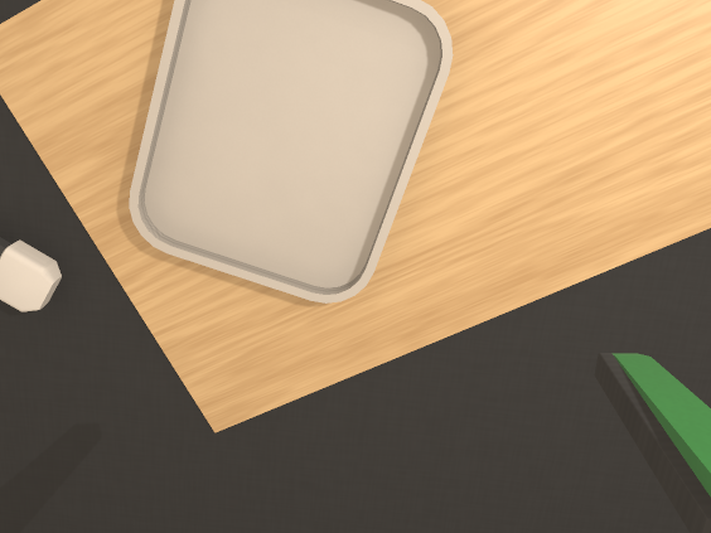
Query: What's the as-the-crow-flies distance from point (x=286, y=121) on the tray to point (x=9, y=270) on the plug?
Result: Straight line: 0.145 meters.
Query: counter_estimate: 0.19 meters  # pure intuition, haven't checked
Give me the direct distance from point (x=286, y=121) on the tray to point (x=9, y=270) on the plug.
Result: I'd say 0.145 meters.
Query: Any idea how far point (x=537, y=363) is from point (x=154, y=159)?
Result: Just about 0.205 meters.
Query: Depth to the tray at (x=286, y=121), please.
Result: It's about 0.284 meters away.
